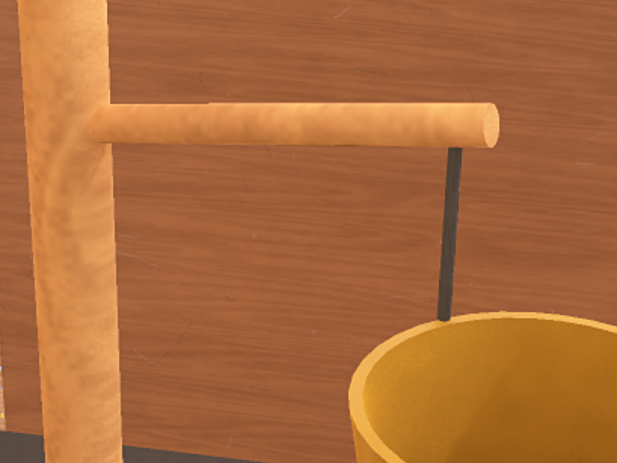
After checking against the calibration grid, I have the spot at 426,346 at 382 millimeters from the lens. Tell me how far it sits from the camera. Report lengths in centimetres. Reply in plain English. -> That's 38.2 cm.
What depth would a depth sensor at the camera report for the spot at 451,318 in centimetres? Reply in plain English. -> It's 38.7 cm away.
